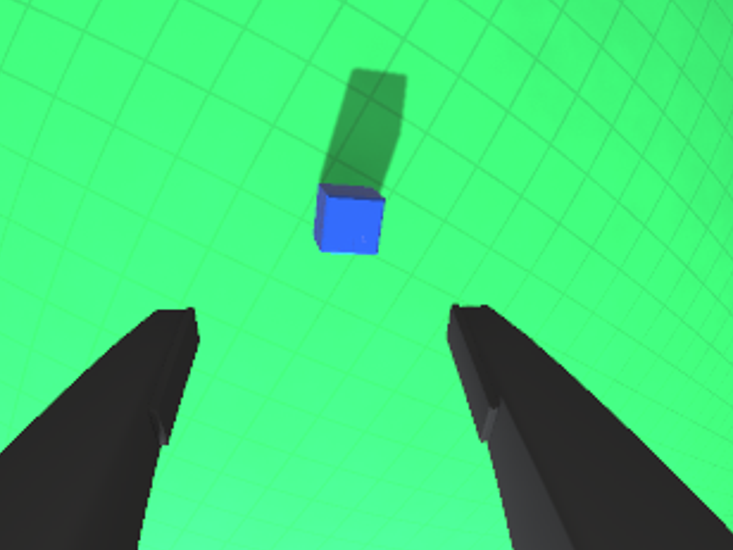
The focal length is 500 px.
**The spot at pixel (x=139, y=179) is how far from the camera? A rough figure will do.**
Around 23 centimetres

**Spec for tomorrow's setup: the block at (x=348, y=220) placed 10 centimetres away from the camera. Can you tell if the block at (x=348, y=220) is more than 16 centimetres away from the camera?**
Yes

